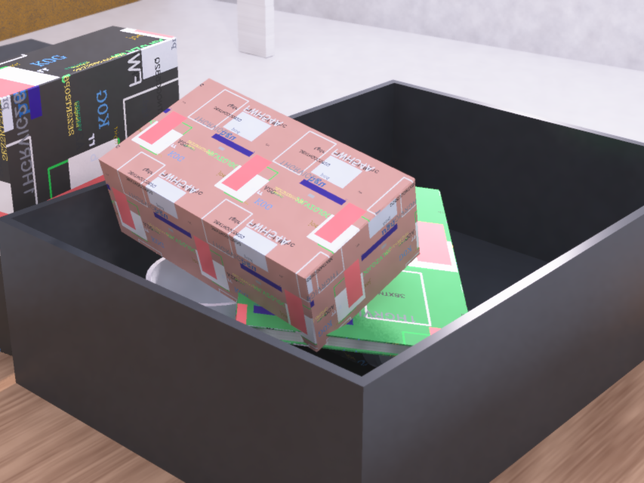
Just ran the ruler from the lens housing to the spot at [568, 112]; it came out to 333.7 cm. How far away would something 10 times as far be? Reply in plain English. Going by the figure you gave, it's 3337 cm.
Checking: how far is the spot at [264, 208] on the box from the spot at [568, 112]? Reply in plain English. I get 276 cm.
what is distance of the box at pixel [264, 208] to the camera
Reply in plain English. Depth: 69.6 cm.
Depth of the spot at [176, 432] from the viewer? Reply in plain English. It's 69.6 cm away.
